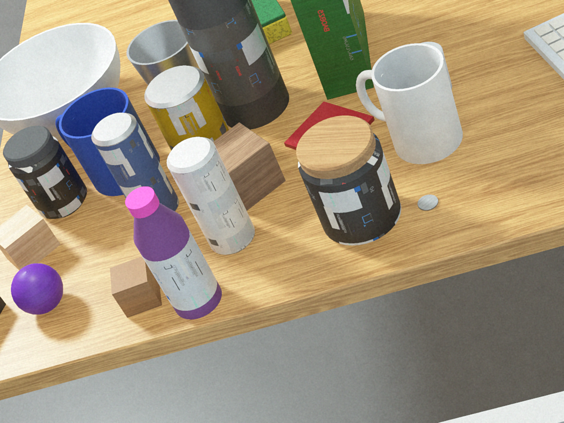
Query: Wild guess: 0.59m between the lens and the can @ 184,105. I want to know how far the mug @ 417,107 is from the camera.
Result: approx. 1.096m
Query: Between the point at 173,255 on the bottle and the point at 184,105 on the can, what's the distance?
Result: approx. 0.227m
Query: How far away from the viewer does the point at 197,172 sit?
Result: approx. 1.06m
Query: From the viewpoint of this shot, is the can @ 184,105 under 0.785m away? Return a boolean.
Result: false
